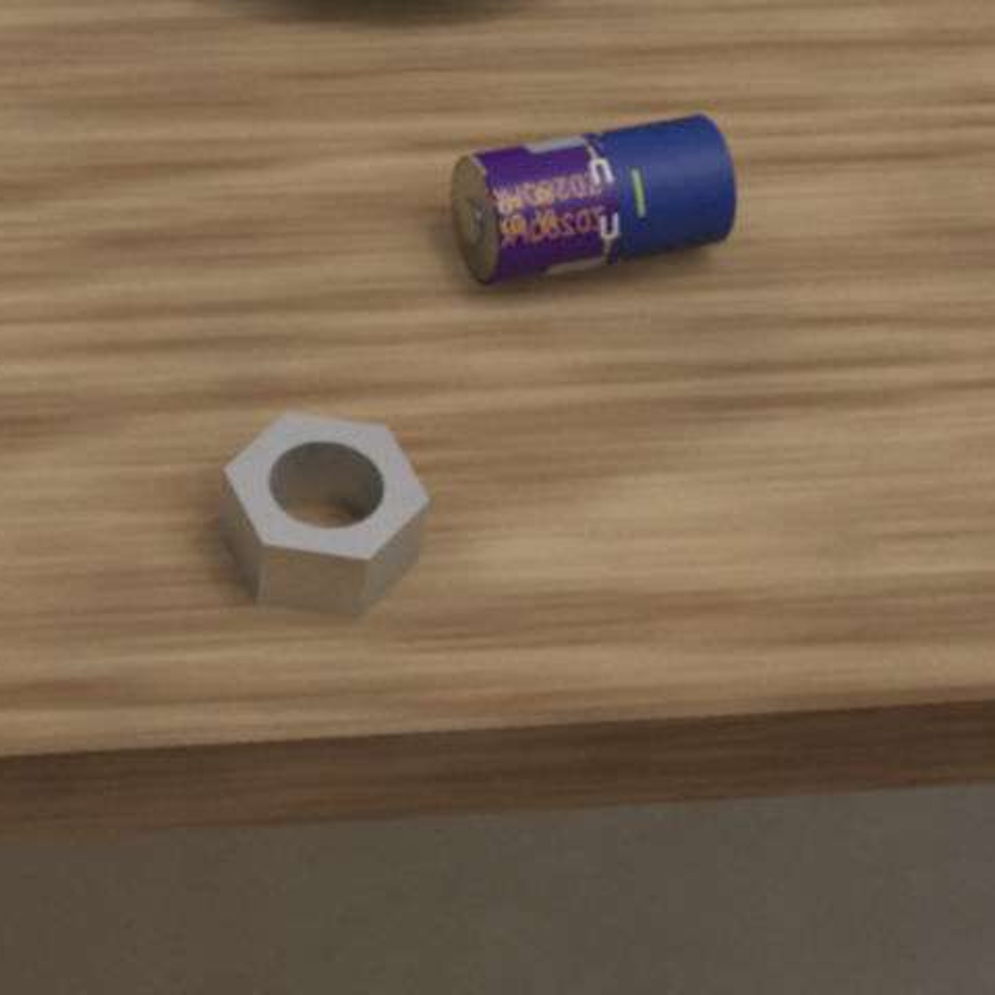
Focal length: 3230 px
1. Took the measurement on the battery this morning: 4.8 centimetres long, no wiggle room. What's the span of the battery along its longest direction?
4.8 centimetres
